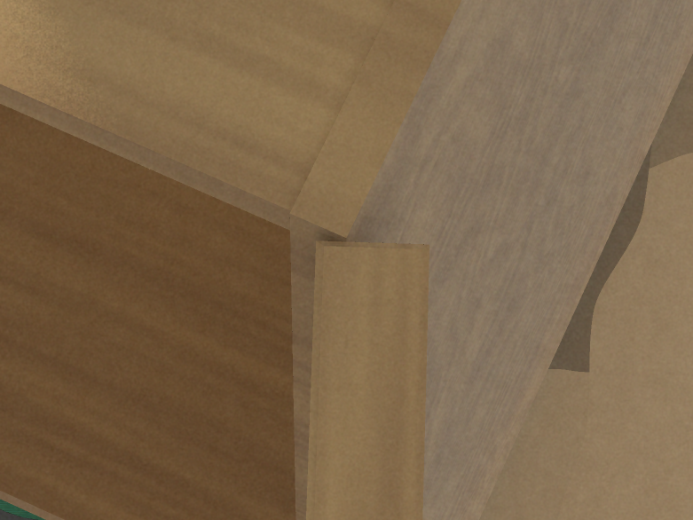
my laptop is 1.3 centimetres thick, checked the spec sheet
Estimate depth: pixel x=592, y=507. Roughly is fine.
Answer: 91 centimetres.
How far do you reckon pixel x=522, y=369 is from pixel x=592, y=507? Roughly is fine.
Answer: 10 centimetres.
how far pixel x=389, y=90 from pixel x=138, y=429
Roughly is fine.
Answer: 24 centimetres.
